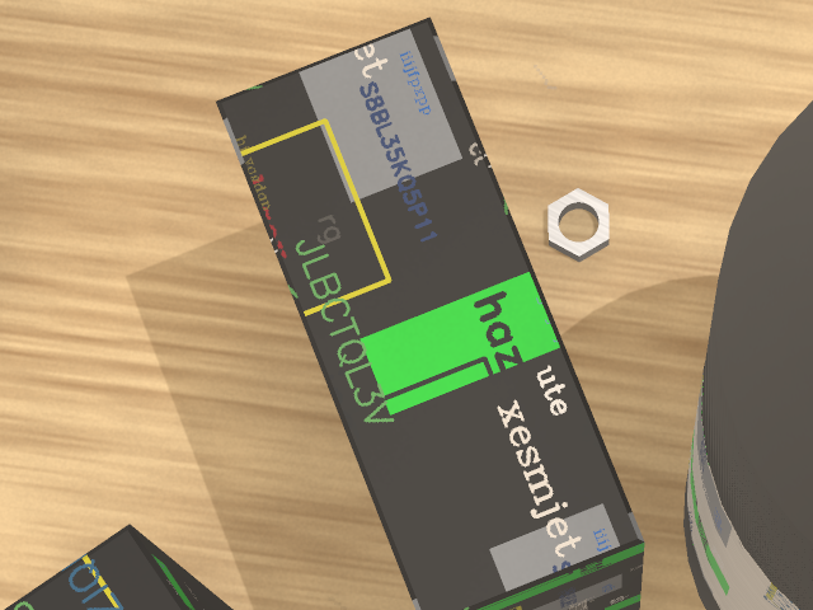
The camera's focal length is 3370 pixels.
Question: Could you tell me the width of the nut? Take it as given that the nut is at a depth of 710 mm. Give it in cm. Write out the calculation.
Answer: Distance from the camera = 71.0 cm (as stated)
Opposite edges: (549, 225), (608, 223)
Span in the image = sqrt((608 - 549)^2 + (225 - 223)^2) = 59 px
Physical span = distance from the camera * span in the image / focal length = 71.0 * 59 / 3370 = 1.2 cm
